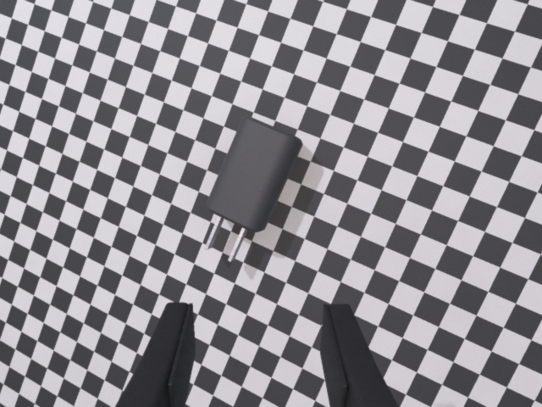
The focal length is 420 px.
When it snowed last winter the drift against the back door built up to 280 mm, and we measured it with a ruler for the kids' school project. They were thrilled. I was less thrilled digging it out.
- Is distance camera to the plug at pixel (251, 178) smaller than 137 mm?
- No.
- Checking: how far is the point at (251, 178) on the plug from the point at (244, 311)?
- I get 69 mm.
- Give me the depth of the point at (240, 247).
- Somewhere near 208 mm.
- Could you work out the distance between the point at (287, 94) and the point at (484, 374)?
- About 153 mm apart.
